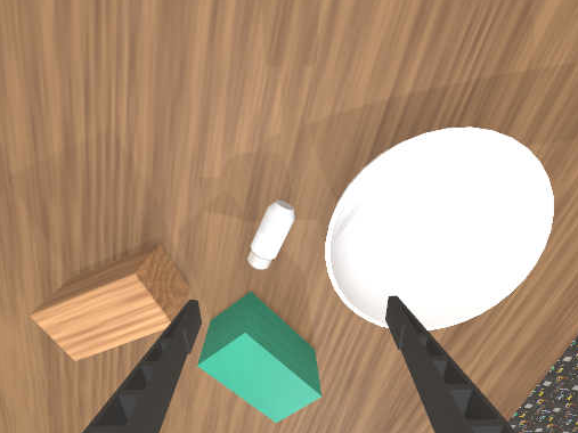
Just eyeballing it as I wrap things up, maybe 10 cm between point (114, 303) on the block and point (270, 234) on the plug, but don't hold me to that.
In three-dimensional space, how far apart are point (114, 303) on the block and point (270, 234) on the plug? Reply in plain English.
A string stretched from point (114, 303) on the block to point (270, 234) on the plug would measure 12 cm.

